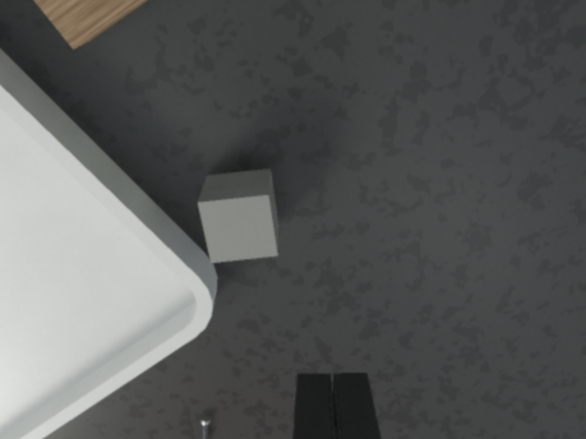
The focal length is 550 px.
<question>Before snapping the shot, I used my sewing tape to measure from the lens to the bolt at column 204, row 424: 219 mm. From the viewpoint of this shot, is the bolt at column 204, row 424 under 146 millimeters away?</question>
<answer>no</answer>
